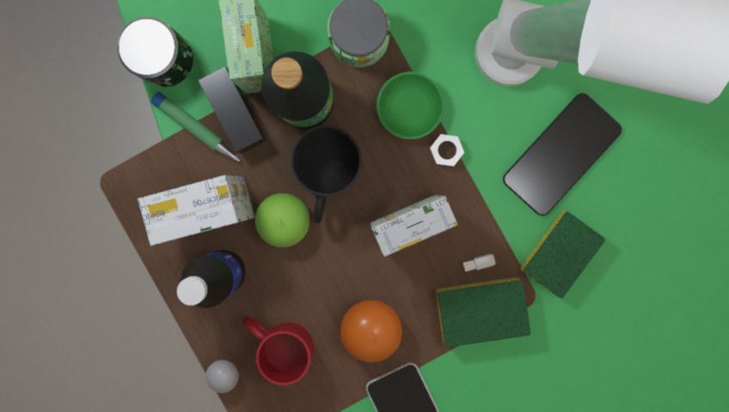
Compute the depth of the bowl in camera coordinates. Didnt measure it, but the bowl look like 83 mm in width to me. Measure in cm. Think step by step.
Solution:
Physical span ~ 8.7 cm
Opposite edges: (376, 105), (444, 105)
Apparent span = 444 - 376 = 68 px
Focal length ~ 940 px
Depth = focal length * physical span / apparent span = 940 * 8.7 / 68 = 120.3 cm
